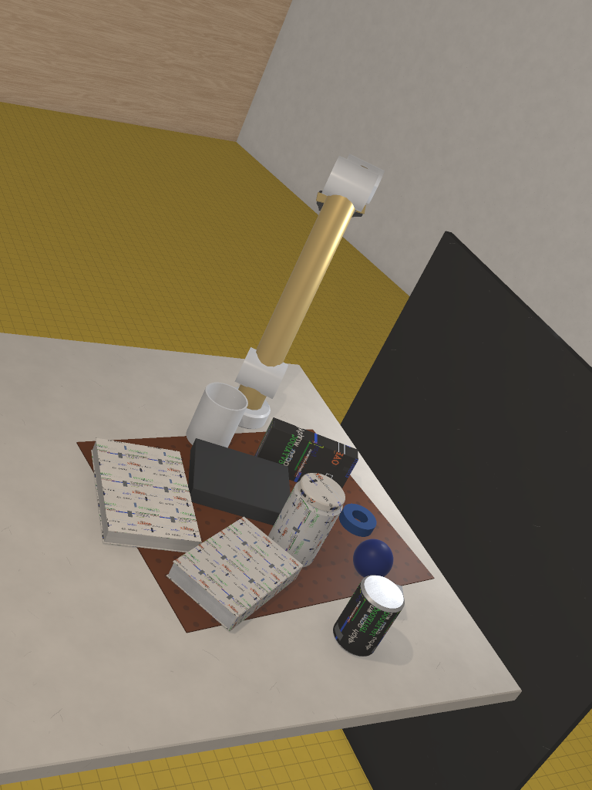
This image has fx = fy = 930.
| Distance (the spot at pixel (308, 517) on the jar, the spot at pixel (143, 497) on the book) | 27 cm |
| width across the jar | 8 cm |
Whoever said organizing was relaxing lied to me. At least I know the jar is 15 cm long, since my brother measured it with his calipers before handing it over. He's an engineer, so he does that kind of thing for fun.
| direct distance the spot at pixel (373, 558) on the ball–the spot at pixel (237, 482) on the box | 29 cm |
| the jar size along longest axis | 15 cm |
